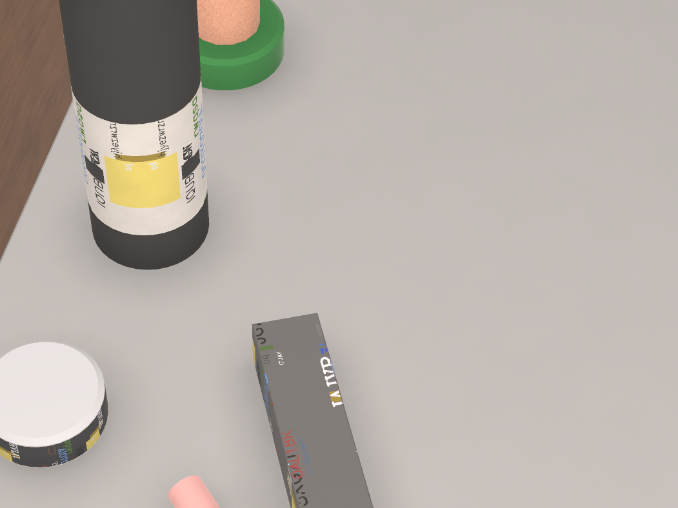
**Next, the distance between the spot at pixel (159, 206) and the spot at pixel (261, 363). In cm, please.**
13.7

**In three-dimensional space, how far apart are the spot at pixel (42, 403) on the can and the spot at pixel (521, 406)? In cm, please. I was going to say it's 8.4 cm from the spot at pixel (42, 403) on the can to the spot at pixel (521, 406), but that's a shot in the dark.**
32.6

